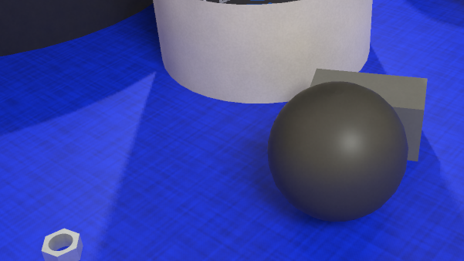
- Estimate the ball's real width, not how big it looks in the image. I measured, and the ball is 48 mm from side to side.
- 48 mm
